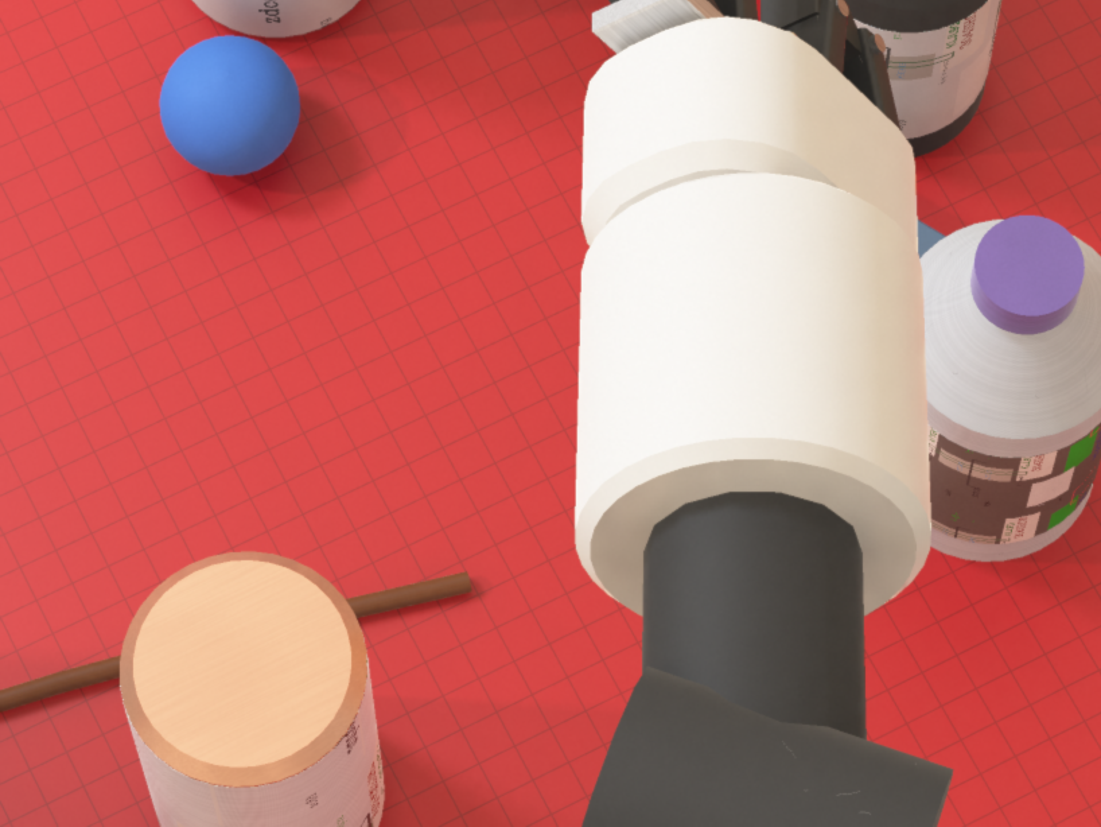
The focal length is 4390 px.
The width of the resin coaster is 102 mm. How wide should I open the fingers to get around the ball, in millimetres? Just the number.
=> 42
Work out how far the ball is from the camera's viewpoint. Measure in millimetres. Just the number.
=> 1320
